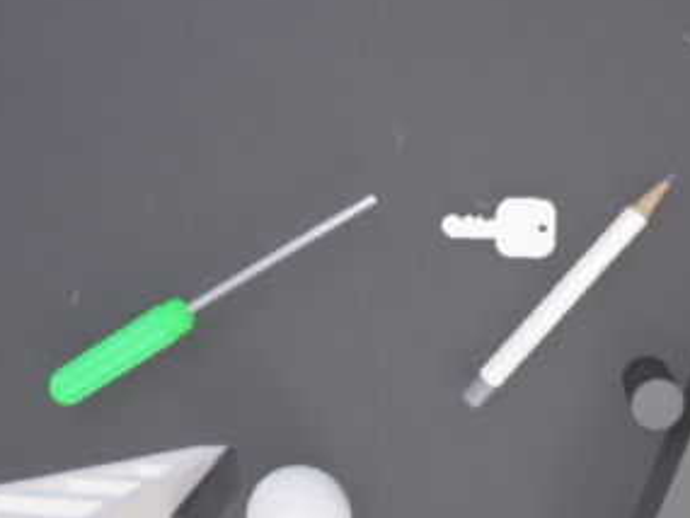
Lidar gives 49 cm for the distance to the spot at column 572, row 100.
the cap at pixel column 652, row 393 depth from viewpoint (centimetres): 46.4
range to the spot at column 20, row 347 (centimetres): 56.1
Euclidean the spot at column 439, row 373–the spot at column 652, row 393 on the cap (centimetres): 11.3
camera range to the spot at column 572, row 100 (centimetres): 49
